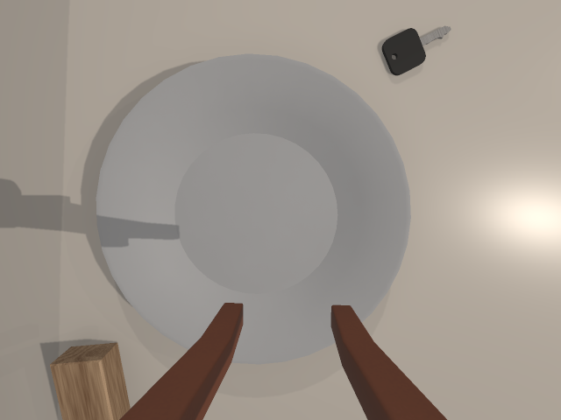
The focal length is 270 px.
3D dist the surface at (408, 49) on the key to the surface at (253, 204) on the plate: 144 mm
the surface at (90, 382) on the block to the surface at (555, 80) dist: 379 mm
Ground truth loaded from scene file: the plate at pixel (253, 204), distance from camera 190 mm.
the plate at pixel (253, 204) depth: 190 mm
